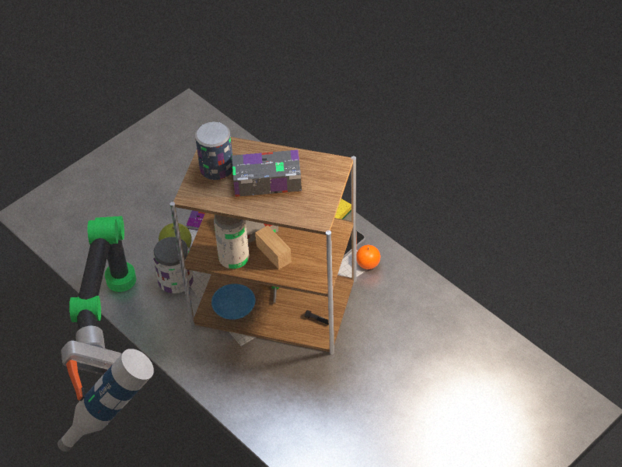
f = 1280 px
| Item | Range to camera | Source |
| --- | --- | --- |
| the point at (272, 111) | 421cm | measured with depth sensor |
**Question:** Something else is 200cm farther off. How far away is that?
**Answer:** 621cm.

